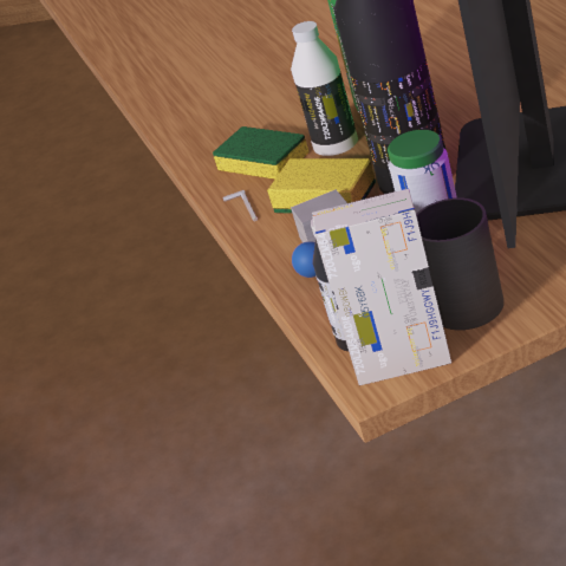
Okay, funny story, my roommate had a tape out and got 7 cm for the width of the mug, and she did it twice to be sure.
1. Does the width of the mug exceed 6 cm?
Yes
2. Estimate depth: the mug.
145 cm
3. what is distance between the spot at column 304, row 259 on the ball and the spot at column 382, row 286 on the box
24 cm
